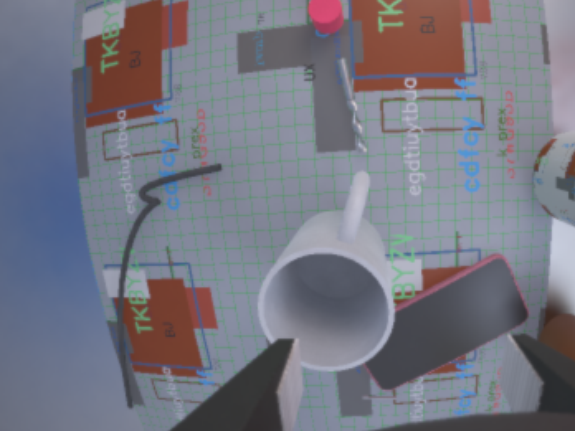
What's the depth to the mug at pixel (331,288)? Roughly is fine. The range from the camera to the mug at pixel (331,288) is 31cm.
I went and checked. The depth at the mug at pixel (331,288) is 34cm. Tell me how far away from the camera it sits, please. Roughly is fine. The range from the camera to the mug at pixel (331,288) is 34cm.
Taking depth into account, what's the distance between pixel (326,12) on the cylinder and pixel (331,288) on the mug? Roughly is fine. The segment joining pixel (326,12) on the cylinder and pixel (331,288) on the mug has a length of 23cm.
